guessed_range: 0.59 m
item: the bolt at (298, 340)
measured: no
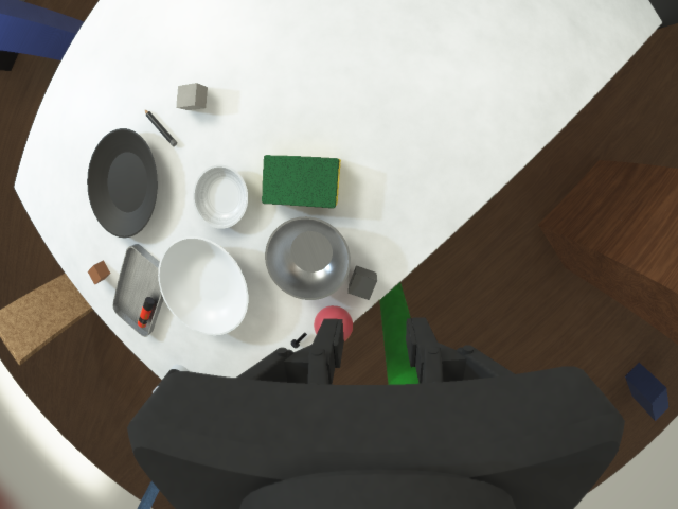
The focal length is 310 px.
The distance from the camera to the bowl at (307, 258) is 0.43 m.
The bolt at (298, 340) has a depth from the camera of 0.47 m.
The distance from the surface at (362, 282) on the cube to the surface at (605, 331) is 1.92 m.
